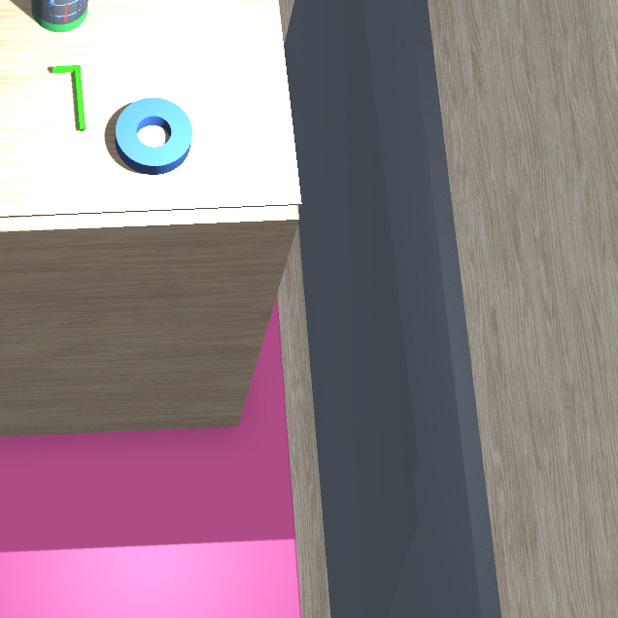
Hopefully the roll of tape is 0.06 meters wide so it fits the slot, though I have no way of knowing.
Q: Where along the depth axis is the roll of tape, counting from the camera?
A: roughly 1.76 meters
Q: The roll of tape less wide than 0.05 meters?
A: nope
